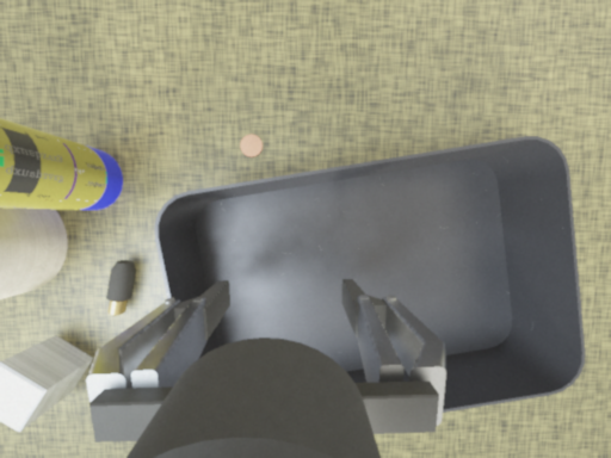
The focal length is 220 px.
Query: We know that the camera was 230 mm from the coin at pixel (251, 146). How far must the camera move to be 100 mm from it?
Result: 130 mm
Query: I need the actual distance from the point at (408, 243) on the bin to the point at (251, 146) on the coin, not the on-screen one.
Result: 195 mm
